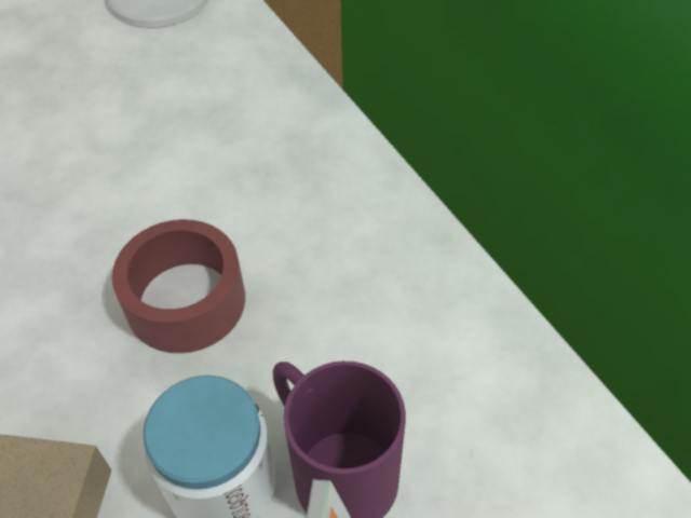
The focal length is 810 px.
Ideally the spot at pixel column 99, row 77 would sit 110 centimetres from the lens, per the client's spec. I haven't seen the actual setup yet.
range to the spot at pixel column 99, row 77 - 84.1 centimetres.
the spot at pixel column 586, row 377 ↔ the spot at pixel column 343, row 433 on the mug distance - 19.5 centimetres.
